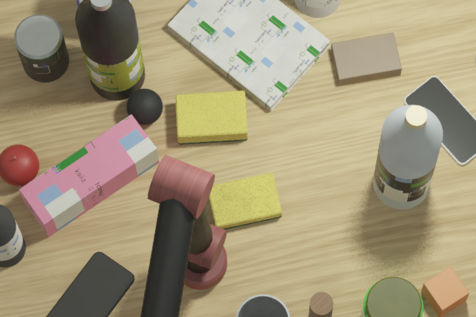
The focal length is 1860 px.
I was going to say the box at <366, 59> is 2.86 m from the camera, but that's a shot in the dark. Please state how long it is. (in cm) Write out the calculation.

Distance ≈ 292.1 cm
Edges: (334, 64), (398, 53)
Size in the image = √((398 − 334)² + (64 − 53)²) = 65 px
True size = distance × size in the image ÷ focal length = 292.1 × 65 ÷ 1860 = 10.2 cm
